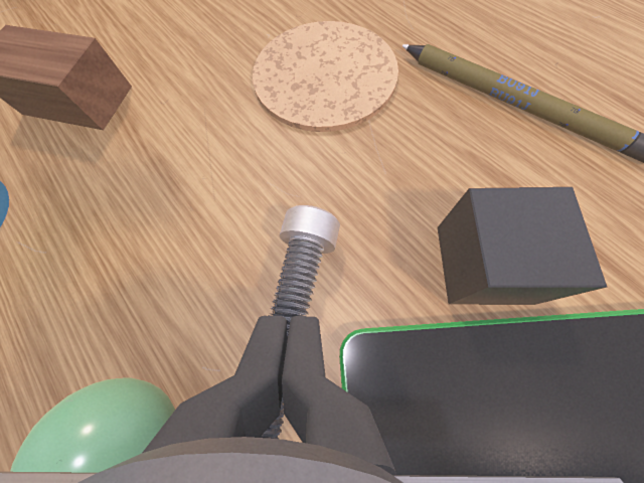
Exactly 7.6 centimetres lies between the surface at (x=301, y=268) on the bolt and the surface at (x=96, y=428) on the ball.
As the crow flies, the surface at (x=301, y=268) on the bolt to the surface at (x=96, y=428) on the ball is 7.6 centimetres.
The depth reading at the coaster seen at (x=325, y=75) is 17.2 centimetres.
